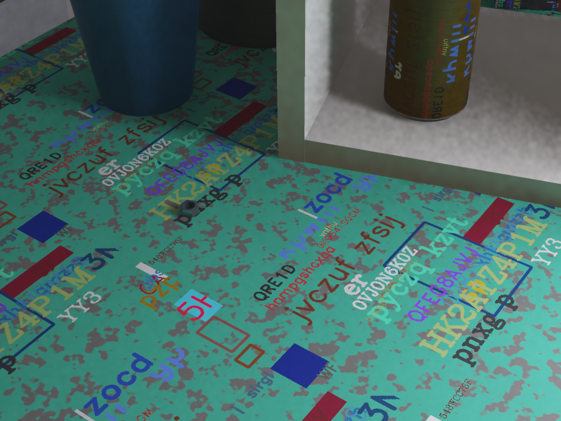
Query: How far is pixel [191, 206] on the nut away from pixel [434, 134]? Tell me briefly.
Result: Measured in 3D, the distance from pixel [191, 206] on the nut to pixel [434, 134] is 6.1 inches.
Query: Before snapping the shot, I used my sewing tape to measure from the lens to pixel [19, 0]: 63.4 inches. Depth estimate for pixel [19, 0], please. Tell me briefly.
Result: The camera is separated from pixel [19, 0] by 63.4 inches.
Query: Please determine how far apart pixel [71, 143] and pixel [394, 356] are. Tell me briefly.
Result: The segment joining pixel [71, 143] and pixel [394, 356] has a length of 10.3 inches.
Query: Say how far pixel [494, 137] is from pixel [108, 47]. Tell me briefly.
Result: Between pixel [494, 137] and pixel [108, 47], the distance is 9.6 inches.
